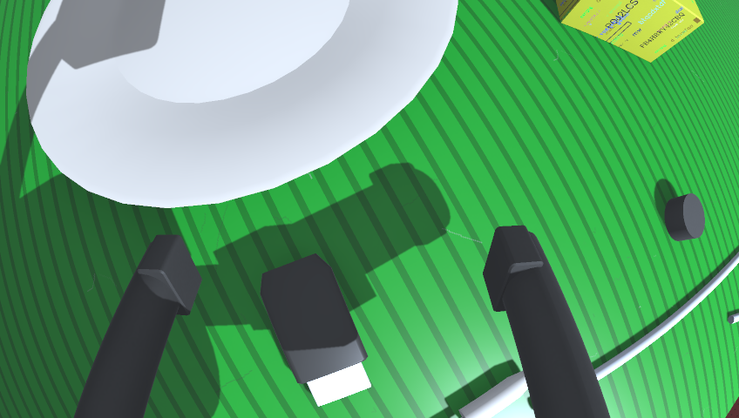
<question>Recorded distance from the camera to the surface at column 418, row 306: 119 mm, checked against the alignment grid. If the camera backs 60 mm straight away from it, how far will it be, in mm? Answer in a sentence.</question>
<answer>That would be 179 mm.</answer>
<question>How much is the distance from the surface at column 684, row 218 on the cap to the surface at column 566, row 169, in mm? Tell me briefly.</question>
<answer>71 mm</answer>
